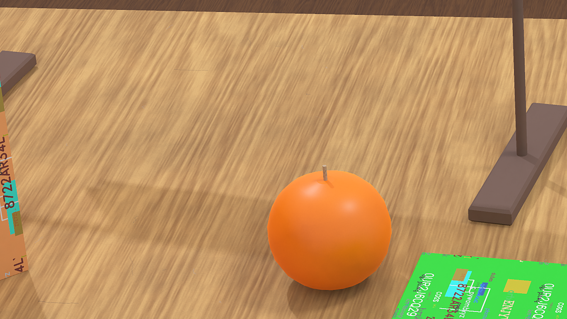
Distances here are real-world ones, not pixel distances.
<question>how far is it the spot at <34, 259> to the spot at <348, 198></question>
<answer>0.23 metres</answer>
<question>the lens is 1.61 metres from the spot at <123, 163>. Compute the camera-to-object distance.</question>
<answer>1.61 metres</answer>
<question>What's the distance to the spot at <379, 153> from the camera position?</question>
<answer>1.59 metres</answer>
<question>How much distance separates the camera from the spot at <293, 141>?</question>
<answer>1.62 metres</answer>
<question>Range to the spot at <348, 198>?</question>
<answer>1.4 metres</answer>
